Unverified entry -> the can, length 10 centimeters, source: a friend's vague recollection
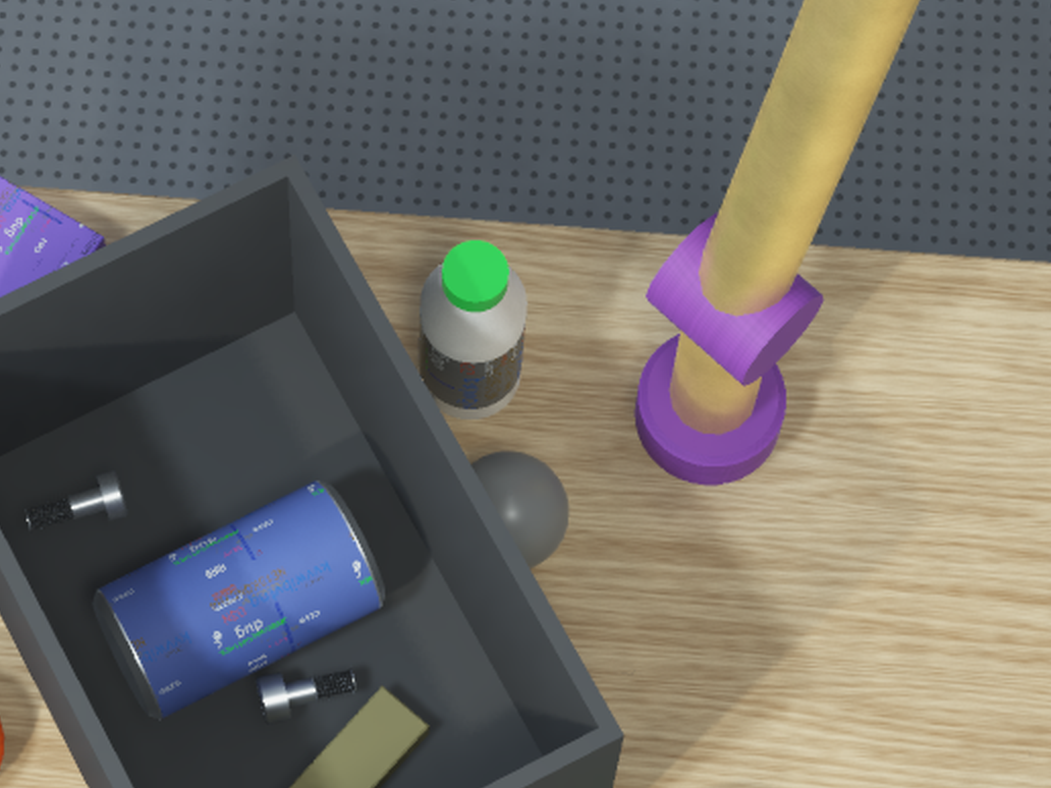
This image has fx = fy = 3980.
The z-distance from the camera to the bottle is 181 centimeters.
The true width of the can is 6 centimeters.
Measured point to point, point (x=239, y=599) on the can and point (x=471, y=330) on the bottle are 16 centimeters apart.
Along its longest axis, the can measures 12 centimeters.
